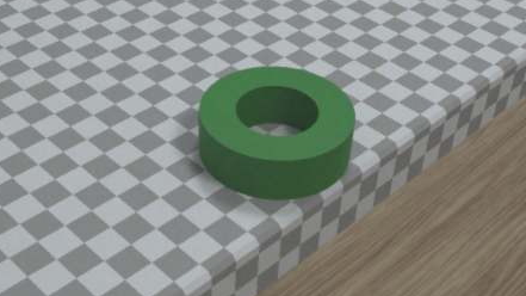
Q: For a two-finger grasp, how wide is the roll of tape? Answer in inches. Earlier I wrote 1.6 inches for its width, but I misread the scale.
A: about 2.2 inches
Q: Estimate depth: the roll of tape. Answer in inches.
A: about 12 inches
